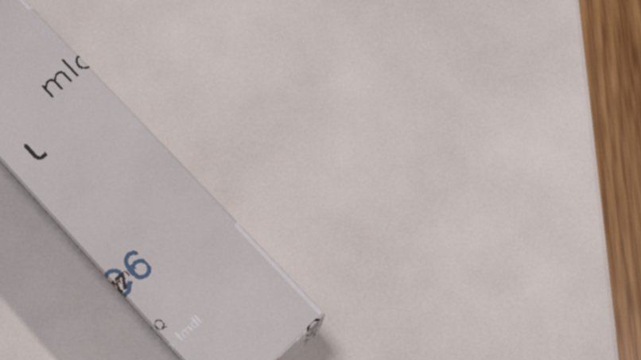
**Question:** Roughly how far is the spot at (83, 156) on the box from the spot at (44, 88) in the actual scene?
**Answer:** 2.6 cm.

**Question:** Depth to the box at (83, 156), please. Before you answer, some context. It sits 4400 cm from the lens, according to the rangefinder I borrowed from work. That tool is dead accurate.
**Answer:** 4400 cm can't be right. It looks like about 33.4 cm.

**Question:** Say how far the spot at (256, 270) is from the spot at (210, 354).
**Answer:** 2.8 cm.

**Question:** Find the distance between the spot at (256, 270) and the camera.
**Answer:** 32.8 cm.

